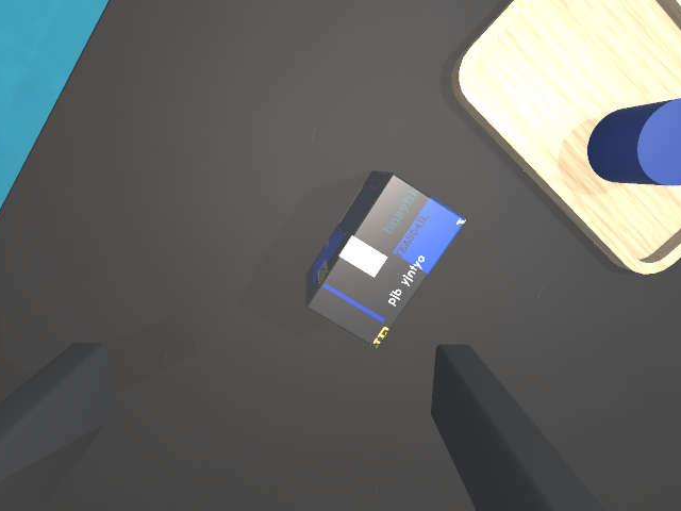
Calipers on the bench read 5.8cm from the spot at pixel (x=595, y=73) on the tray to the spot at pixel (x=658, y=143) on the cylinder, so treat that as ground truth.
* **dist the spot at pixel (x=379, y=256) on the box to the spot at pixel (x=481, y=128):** 11.6cm
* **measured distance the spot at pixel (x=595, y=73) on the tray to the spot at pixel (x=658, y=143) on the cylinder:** 5.8cm
